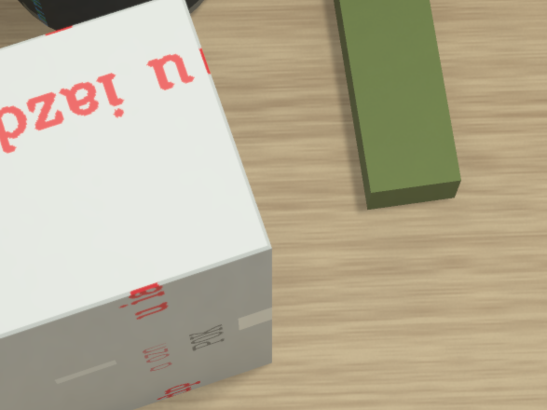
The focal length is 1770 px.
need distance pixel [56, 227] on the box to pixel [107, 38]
4.8 cm
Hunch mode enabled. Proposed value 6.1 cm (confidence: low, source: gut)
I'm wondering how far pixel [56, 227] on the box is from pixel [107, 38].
4.8 cm
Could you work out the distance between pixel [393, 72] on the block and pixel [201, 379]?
11.7 cm
